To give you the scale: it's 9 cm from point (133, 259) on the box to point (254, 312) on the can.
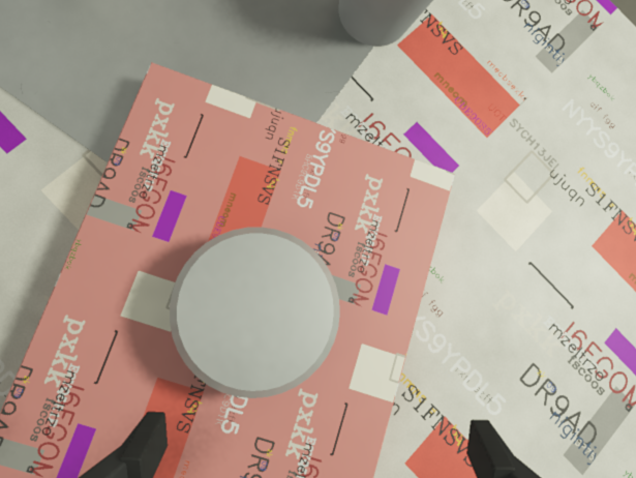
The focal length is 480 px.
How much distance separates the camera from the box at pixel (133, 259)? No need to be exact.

~30 cm

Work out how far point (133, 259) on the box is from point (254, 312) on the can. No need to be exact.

9 cm

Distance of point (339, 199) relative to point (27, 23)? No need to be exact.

~25 cm

